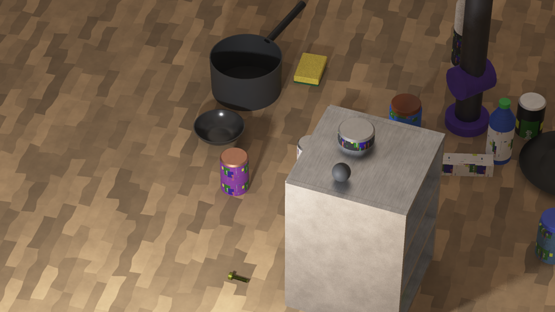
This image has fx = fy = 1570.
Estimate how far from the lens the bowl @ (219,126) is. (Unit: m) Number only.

4.25

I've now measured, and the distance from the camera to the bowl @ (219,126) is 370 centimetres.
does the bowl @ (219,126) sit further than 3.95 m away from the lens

no

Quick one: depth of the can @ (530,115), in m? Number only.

3.62

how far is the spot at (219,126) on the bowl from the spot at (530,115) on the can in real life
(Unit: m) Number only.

0.72

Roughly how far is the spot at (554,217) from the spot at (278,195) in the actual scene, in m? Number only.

0.62

